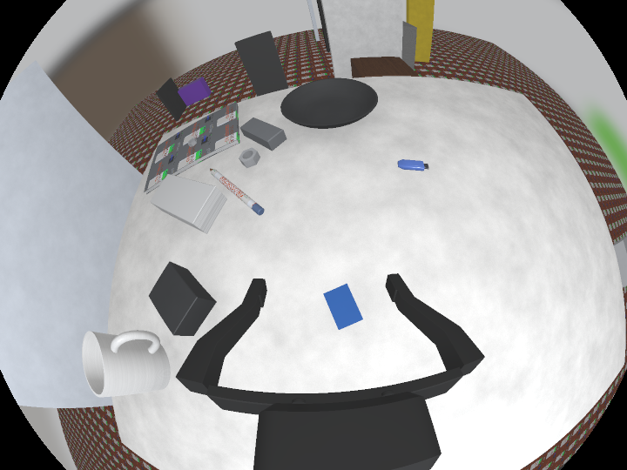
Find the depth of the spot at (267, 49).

121.3 cm.

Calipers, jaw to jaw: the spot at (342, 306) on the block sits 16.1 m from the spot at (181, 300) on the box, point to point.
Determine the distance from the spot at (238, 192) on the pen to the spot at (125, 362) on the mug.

24.6 cm.

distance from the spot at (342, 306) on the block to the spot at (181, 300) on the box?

16.1 m can't be right. It looks like about 16.1 cm.

